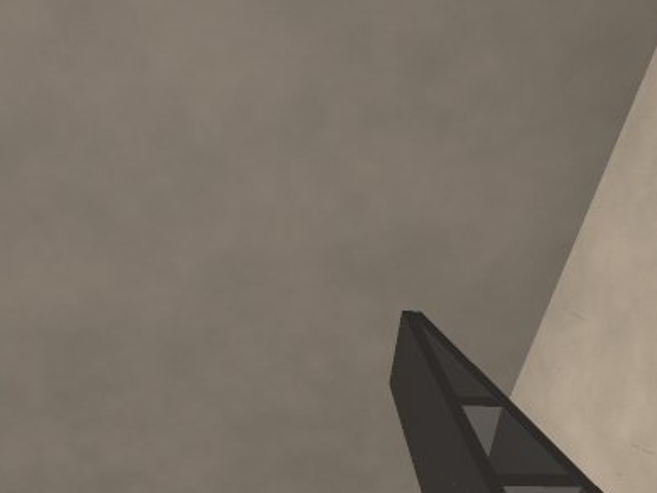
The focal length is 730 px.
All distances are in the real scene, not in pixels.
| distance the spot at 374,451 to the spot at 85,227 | 0.223 metres |
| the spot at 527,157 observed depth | 0.355 metres |
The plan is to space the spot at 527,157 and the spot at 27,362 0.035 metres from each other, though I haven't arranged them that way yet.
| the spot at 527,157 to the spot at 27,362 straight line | 0.28 metres |
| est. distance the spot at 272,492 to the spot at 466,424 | 0.377 metres |
